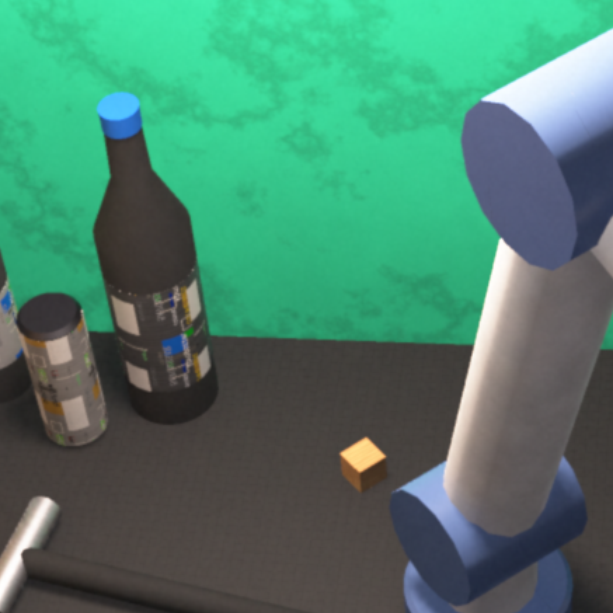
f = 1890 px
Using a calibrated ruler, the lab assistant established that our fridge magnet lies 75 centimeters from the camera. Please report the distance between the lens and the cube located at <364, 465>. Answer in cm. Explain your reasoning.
Physical size ≈ 3.5 cm
Endpoints: (345, 476), (382, 454)
Size in pixels = √((382 - 345)² + (476 - 454)²) = 43 px
Depth = focal length · physical size / size in pixels = 1890 · 3.5 / 43 = 153.8 cm
